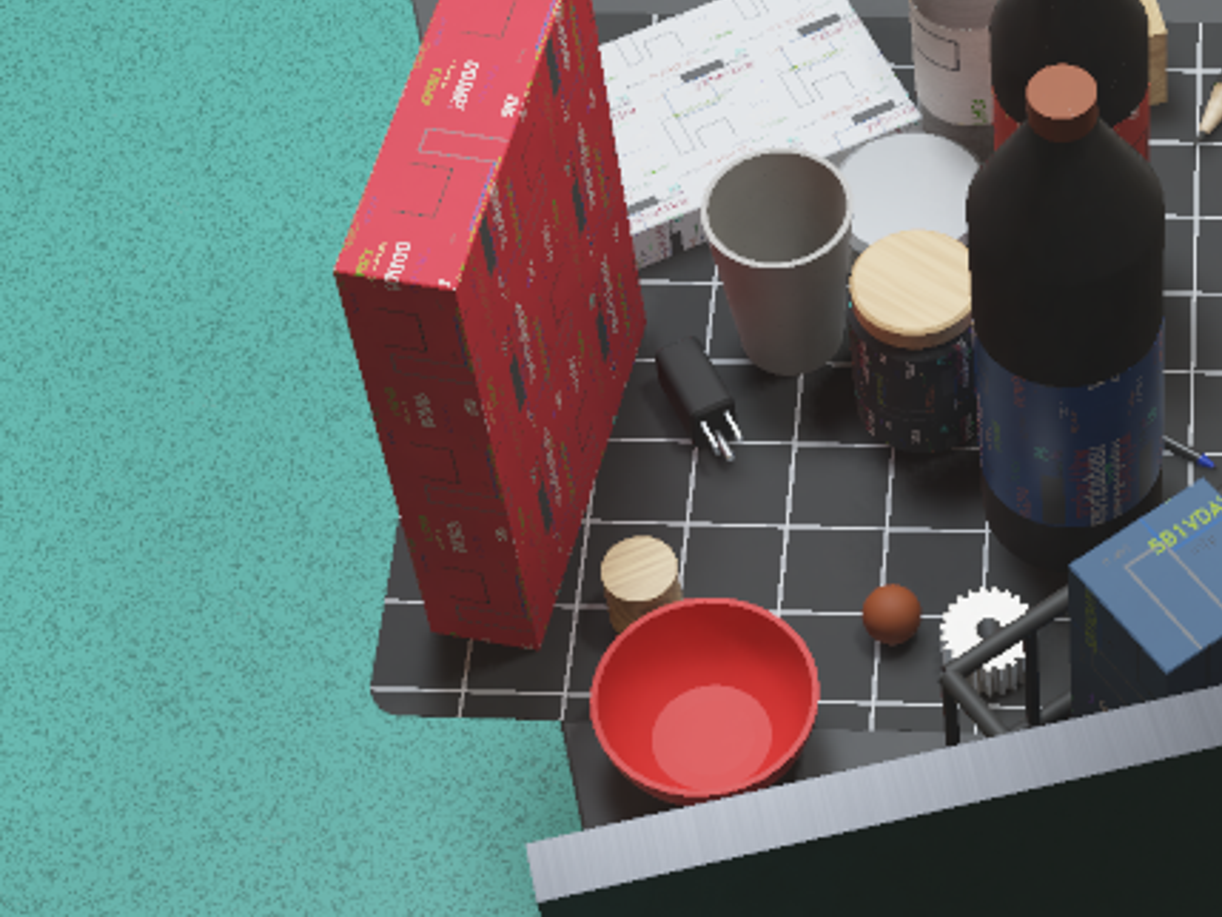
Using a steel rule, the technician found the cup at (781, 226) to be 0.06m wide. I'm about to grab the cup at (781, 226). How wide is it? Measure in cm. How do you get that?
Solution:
Actual size = 6.0 cm (given)
No estimate is needed, so the answer is 6.0 cm.
